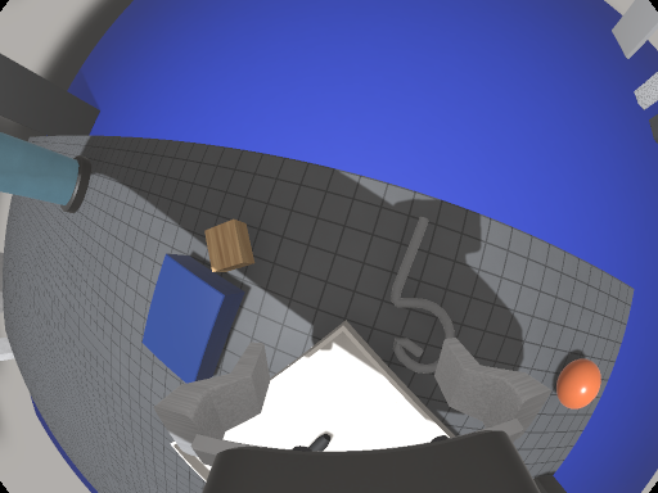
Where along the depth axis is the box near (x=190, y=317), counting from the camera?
~15.4 centimetres

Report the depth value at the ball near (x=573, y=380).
~10.5 centimetres

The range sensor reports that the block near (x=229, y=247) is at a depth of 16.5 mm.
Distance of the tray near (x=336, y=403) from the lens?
~15.9 centimetres

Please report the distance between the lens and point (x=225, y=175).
~19.3 centimetres

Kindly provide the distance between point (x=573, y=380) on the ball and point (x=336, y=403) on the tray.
~18.8 centimetres

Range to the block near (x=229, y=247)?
Roughly 16.5 centimetres. The 16.5 mm figure must have the wrong number or unit.

